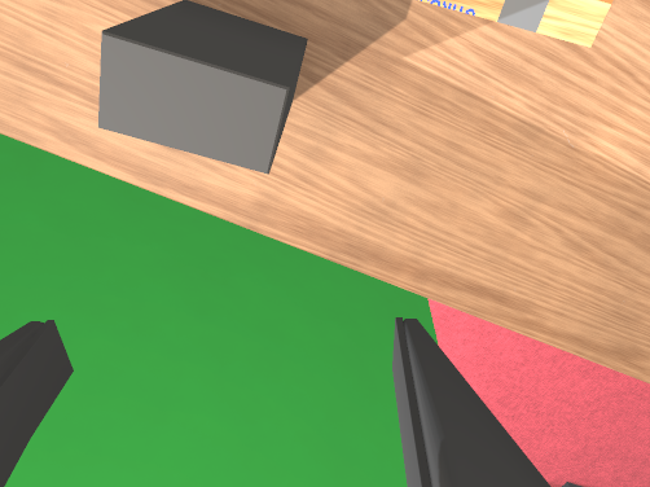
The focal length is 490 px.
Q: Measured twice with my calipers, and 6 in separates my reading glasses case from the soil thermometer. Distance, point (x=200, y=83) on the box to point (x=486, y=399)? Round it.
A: approximately 55 in
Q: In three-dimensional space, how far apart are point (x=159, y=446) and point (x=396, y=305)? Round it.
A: approximately 18 in
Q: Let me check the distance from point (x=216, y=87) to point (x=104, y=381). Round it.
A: approximately 16 in
